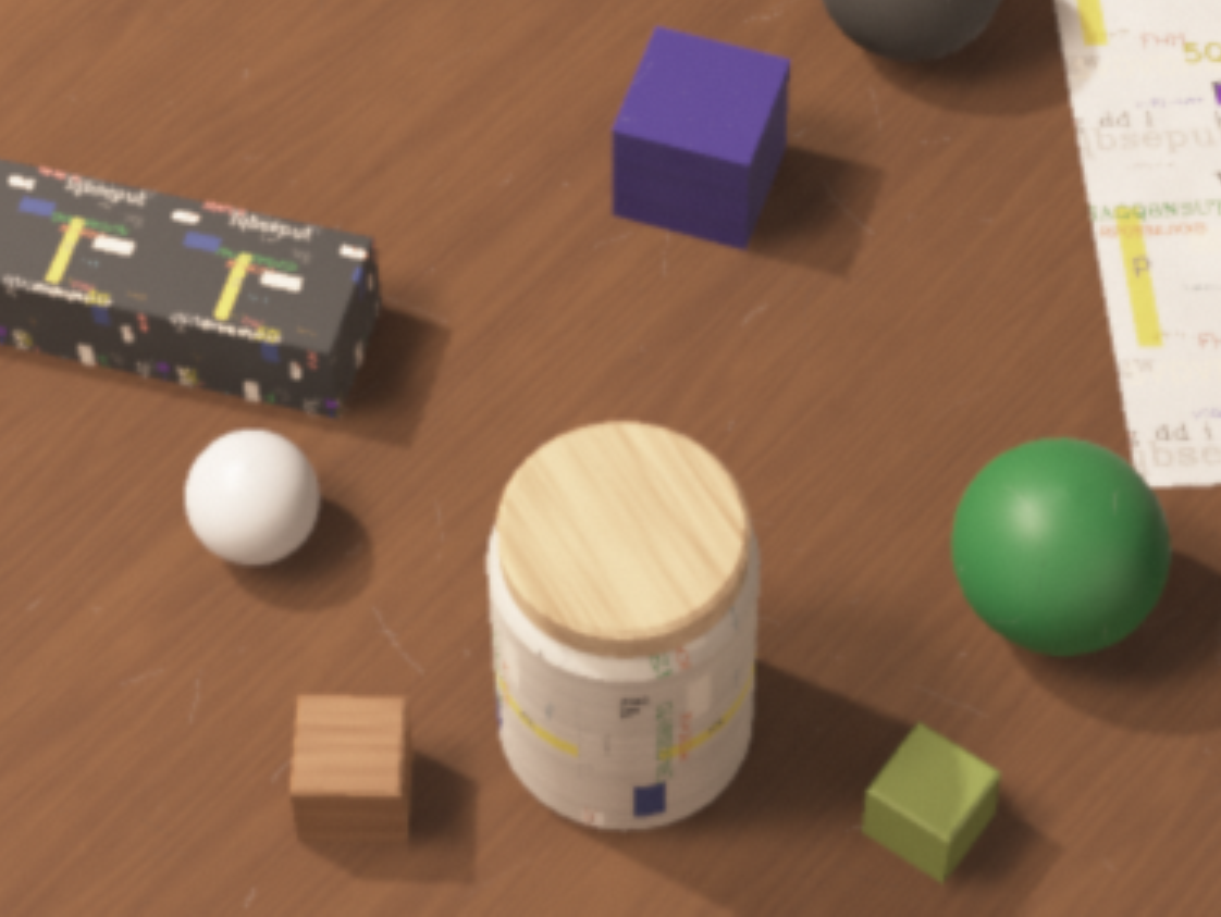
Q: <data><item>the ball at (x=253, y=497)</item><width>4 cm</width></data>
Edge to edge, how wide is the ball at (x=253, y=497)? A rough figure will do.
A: 4 cm
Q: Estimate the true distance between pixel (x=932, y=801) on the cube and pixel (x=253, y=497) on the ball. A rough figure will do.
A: Around 22 cm
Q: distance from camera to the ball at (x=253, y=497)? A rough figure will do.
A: Around 102 cm
